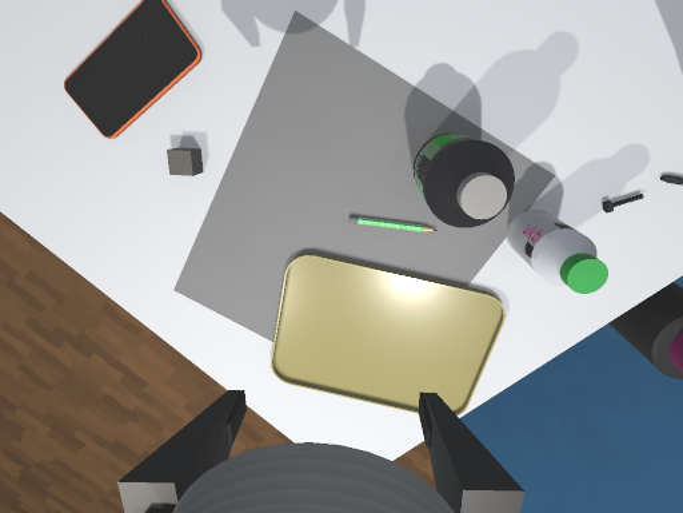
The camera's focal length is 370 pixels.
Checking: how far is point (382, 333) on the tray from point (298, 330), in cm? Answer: 10.4 cm.
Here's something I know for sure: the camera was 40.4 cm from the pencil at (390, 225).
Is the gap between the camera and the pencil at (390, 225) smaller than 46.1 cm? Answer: Yep.
